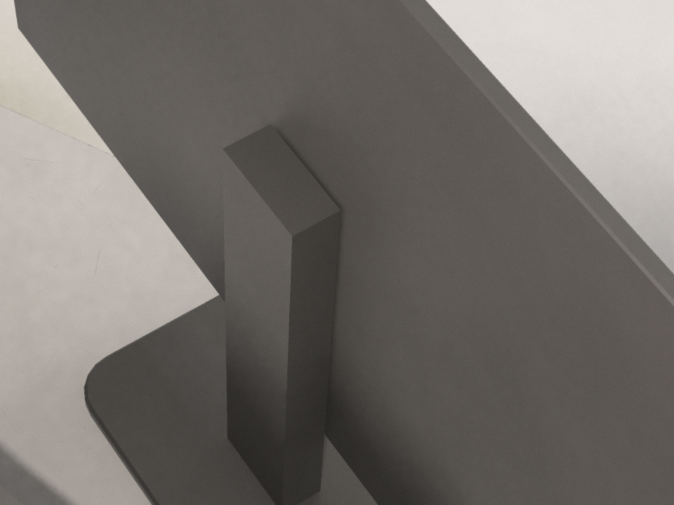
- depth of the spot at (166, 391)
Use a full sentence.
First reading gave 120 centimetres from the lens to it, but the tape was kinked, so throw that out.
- The camera depth at the spot at (166, 391) is 109.5 centimetres.
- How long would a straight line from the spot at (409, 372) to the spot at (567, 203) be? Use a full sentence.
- The straight-line distance between the spot at (409, 372) and the spot at (567, 203) is 22.2 centimetres.
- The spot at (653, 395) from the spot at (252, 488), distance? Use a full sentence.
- The 3D distance between the spot at (653, 395) and the spot at (252, 488) comes to 42.9 centimetres.
